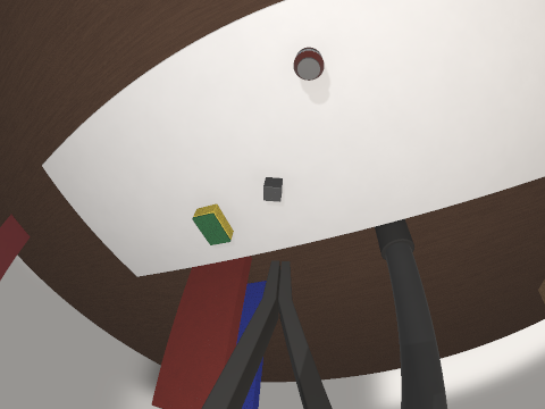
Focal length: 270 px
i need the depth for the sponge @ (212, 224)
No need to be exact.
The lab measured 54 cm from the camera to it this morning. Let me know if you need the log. 54 cm
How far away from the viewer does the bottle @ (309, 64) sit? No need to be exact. 29 cm
